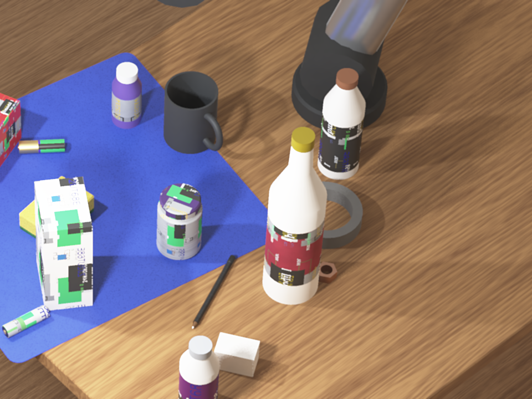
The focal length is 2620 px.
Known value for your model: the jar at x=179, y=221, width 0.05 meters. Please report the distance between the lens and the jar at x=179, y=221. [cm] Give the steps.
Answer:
True span ~ 5.0 cm (your figure)
Edge pixels: (157, 221), (201, 222)
Span in the image = sqrt((201 - 157)**2 + (222 - 221)**2) = 44 px
Depth = focal length * true span / span in the image = 2620 * 5.0 / 44 = 297.7 cm
